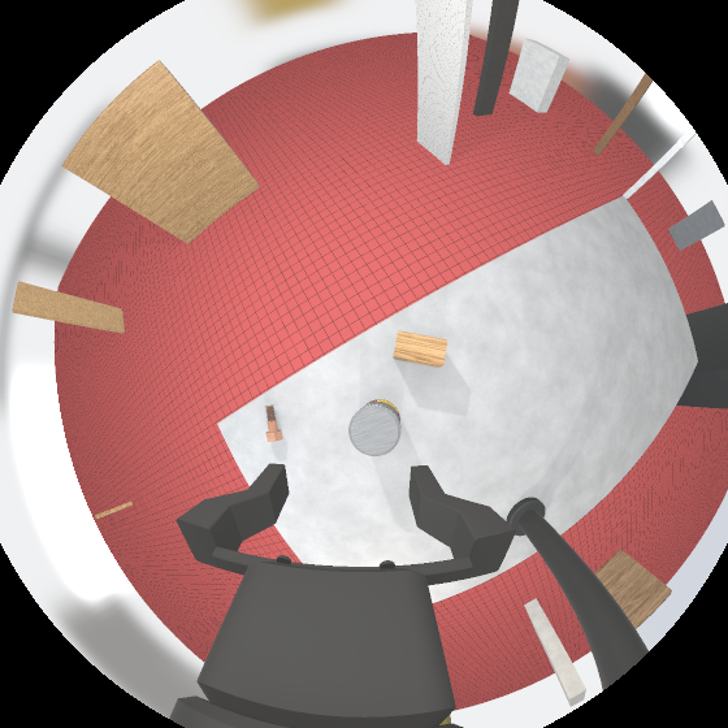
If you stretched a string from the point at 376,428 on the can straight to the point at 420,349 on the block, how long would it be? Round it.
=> 0.14m
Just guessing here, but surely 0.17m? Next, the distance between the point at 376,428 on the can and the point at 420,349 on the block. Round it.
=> 0.14m
